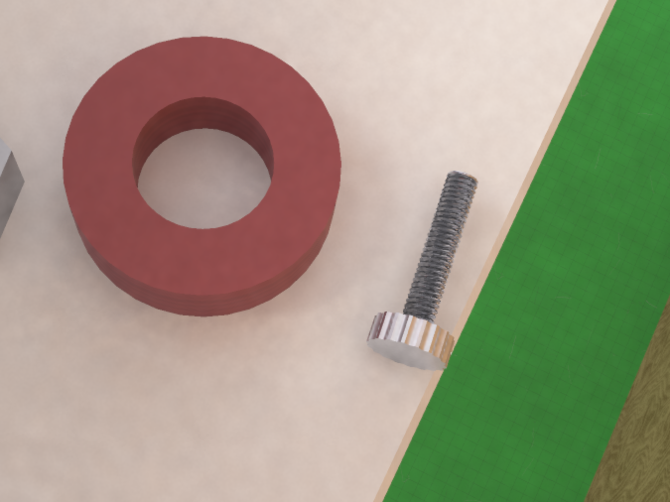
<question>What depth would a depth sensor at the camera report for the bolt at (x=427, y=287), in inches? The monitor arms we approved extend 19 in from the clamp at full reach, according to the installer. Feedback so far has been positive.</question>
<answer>12.1 in</answer>
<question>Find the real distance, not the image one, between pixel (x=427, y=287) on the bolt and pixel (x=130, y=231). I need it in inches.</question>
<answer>2.7 in</answer>
